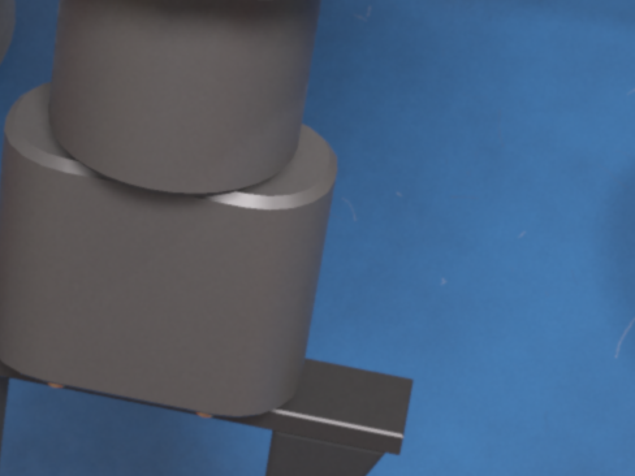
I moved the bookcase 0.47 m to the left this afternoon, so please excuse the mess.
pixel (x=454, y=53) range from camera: 0.864 m
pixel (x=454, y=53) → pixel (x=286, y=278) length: 0.347 m
